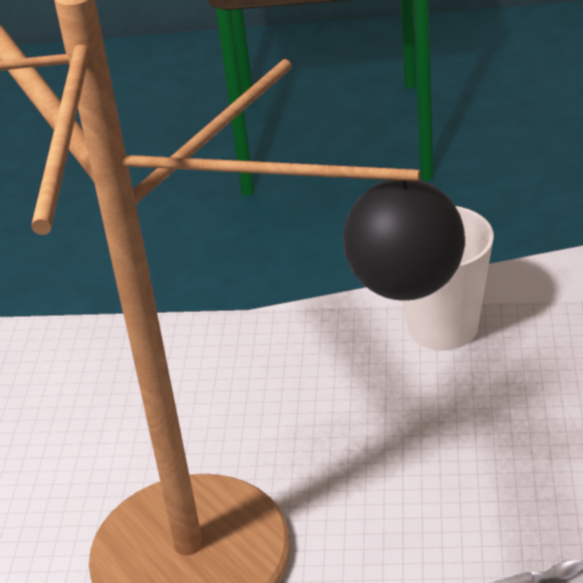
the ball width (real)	6.5 cm
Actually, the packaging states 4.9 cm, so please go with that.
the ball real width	4.9 cm
